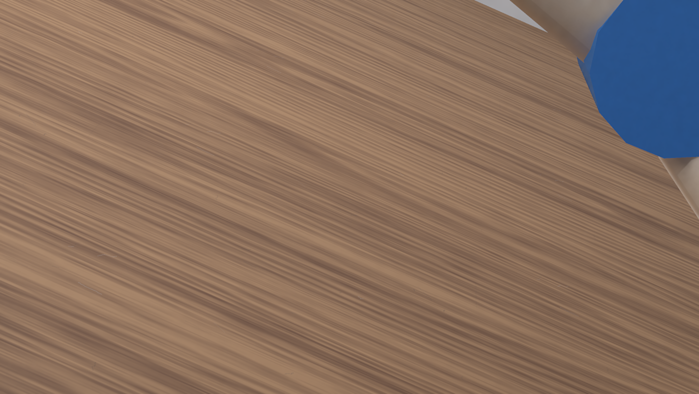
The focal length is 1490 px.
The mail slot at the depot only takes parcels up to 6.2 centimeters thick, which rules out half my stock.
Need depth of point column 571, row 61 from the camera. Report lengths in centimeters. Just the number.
225.4

